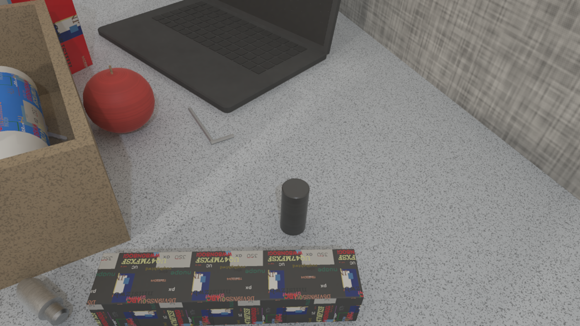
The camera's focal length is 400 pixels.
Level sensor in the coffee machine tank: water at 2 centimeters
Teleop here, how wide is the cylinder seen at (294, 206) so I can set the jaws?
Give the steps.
Distance from the camera: about 36.8 cm
Edge pixels: (281, 206), (307, 207)
Size in the image = sqrt((307 - 281)^2 + (207 - 206)^2) = 26 px
True size = distance from the camera * size in the image / focal length = 36.8 * 26 / 400 = 2.4 cm
